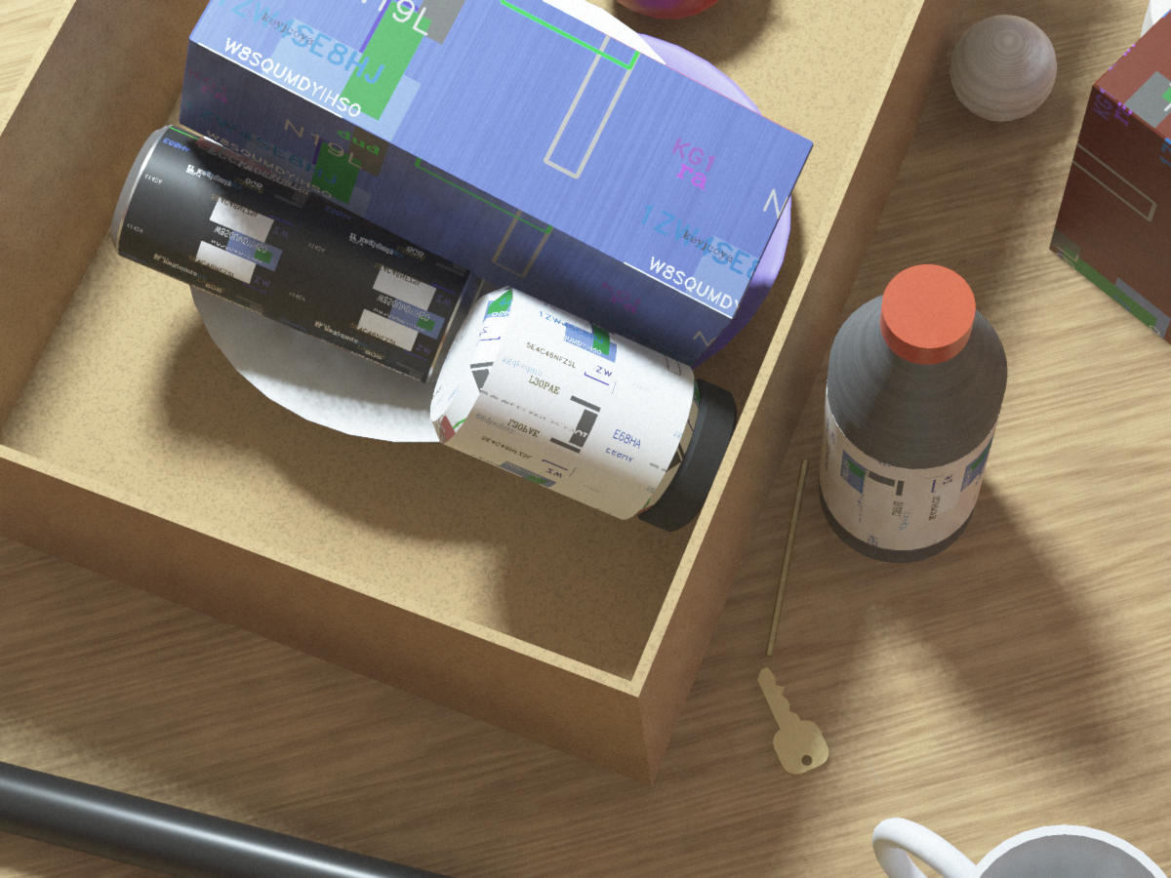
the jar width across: 60 mm.
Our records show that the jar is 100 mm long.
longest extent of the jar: 100 mm.
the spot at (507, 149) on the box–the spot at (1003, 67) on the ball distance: 225 mm.
